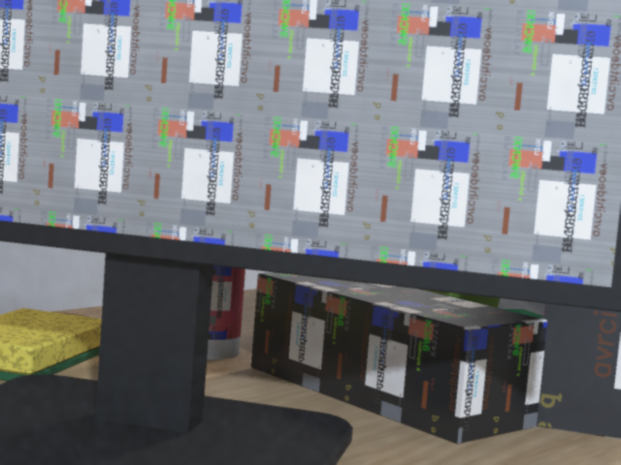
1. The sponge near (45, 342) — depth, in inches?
About 28.2 inches.
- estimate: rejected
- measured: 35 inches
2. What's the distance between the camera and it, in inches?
The depth is 35 inches.
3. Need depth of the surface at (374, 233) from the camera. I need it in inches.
The depth is 26.8 inches.
